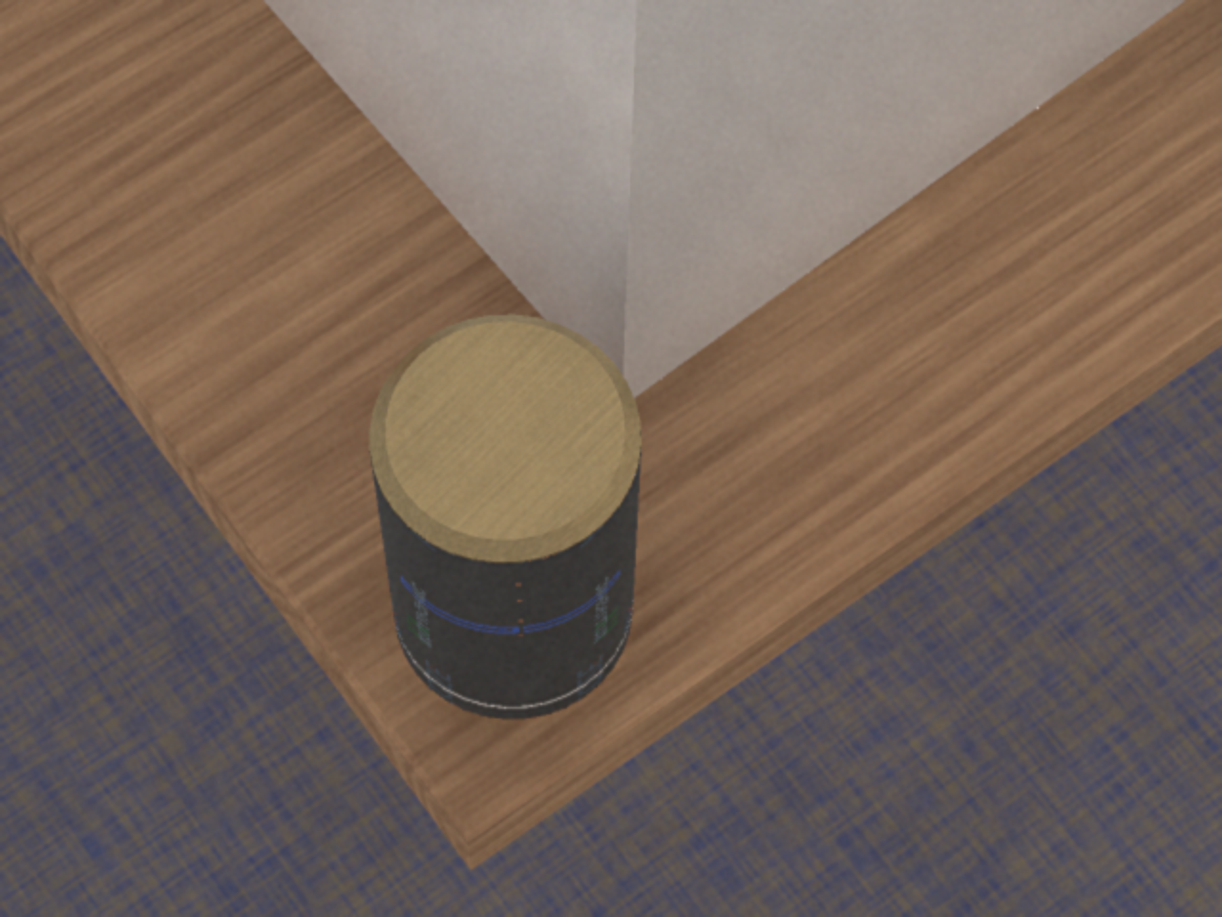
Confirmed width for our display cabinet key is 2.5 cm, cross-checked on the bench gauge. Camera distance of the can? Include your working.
True size: about 6.3 cm
Endpoints: (380, 517), (636, 517)
Size in the image = 636 - 380 = 256 px
Focal length: about 3060 px
Depth = focal length * true size / size in the image = 3060 * 6.3 / 256 = 75.3 cm
